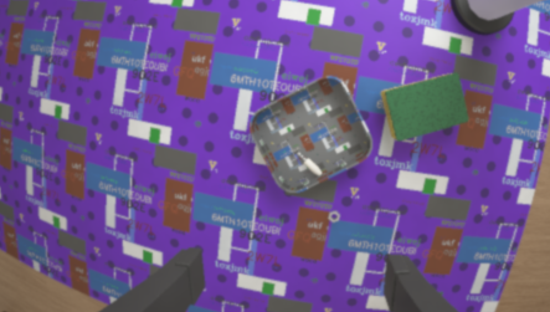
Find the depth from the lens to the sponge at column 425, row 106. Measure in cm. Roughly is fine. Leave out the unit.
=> 36
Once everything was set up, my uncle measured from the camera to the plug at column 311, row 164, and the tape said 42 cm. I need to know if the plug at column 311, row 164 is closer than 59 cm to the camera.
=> yep
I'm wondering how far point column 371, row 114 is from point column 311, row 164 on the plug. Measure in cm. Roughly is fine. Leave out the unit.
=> 10
